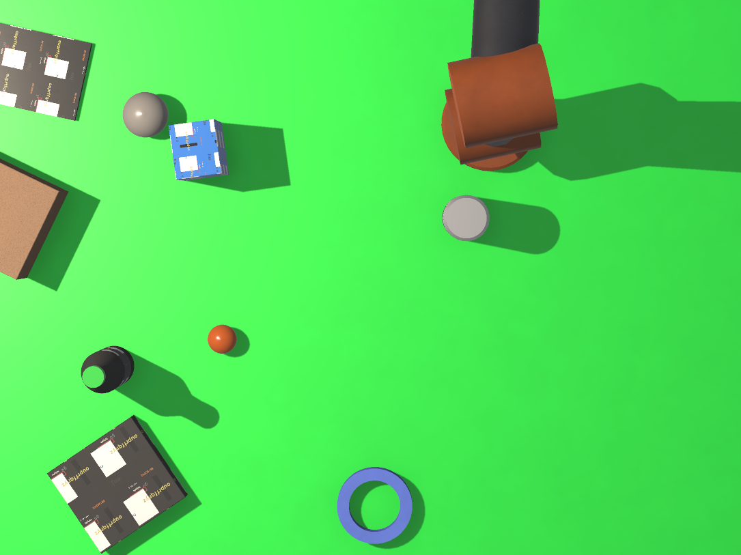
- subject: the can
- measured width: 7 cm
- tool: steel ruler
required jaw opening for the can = 7 cm
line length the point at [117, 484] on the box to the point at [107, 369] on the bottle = 24 cm
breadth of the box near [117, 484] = 16 cm
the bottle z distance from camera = 349 cm
